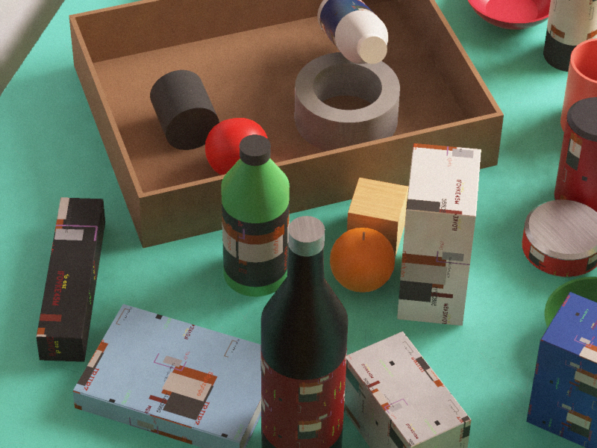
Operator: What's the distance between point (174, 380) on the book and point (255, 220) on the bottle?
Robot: 0.6 ft
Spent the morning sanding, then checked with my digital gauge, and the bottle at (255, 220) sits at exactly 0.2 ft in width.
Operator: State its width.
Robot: 0.2 ft
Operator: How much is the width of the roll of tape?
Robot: 0.3 ft
